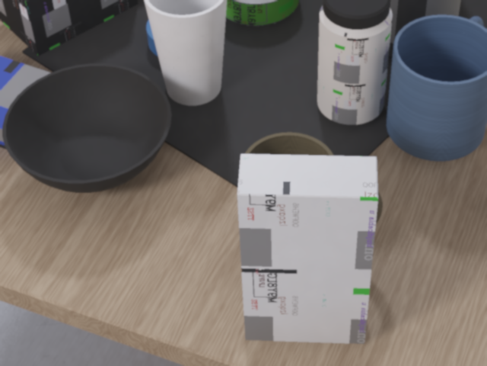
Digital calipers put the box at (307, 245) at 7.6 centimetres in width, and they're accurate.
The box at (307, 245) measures 7.6 centimetres across.
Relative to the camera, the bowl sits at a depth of 81.5 centimetres.
